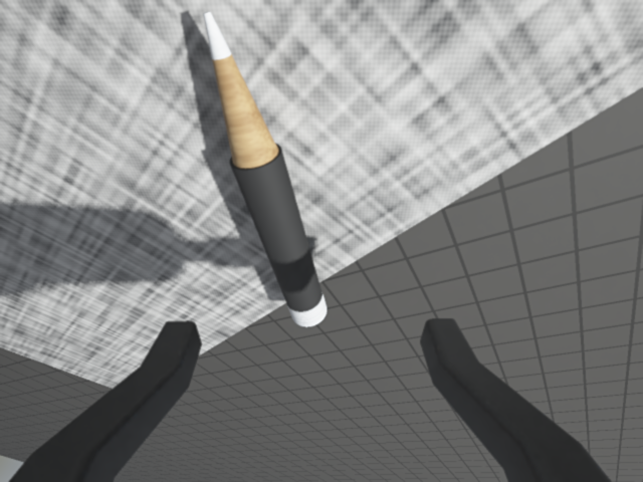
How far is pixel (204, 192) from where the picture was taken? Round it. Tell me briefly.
It's about 14 cm away.
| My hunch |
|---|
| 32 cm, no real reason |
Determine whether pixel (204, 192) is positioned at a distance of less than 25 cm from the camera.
Yes.
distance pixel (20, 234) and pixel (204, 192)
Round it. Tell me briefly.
About 11 cm apart.
